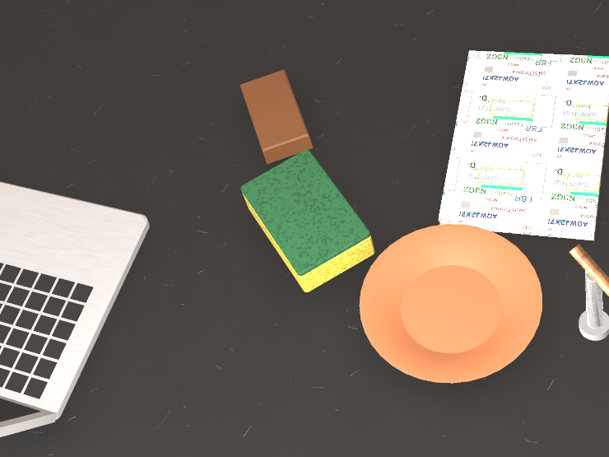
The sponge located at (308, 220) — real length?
4.4 in
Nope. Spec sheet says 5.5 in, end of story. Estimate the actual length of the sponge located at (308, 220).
5.5 in
